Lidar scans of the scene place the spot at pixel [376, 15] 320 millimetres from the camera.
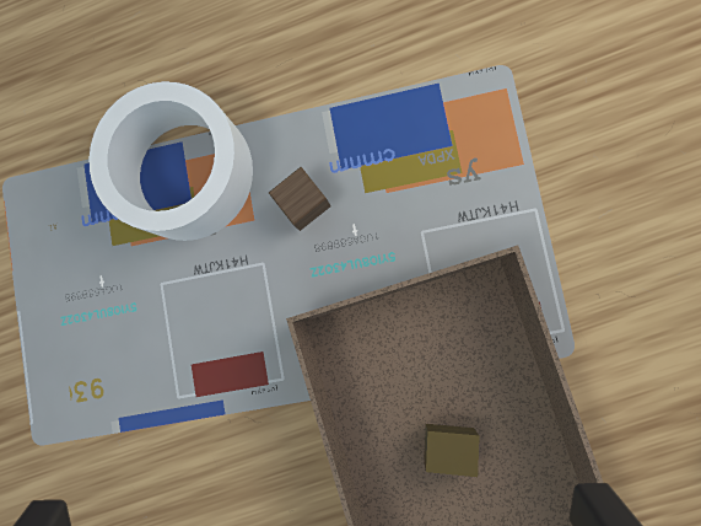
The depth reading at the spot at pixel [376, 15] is 320 millimetres.
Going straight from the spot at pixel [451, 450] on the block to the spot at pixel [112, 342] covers 200 millimetres.
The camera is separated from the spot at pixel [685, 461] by 284 millimetres.
